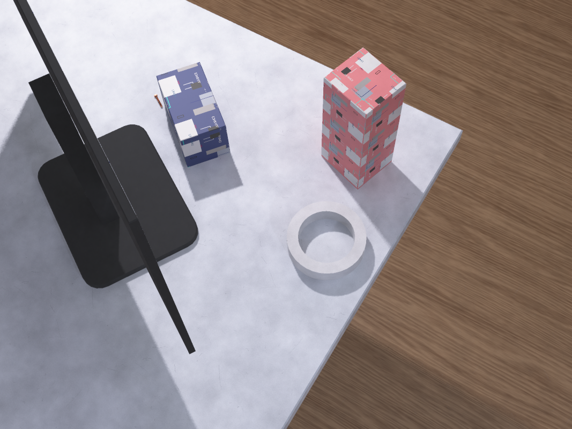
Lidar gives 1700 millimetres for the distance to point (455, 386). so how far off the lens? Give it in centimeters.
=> 170
